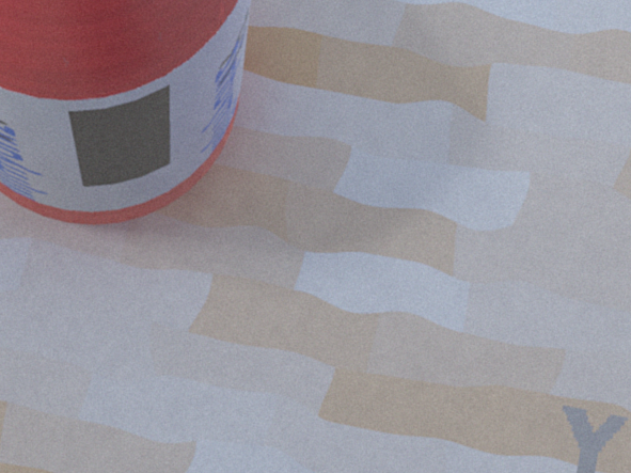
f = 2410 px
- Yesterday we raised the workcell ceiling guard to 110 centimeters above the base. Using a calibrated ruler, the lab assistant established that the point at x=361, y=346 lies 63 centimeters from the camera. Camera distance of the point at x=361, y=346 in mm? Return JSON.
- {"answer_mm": 630}
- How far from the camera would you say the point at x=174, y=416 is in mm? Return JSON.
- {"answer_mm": 624}
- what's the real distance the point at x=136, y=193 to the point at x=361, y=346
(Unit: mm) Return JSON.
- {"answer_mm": 76}
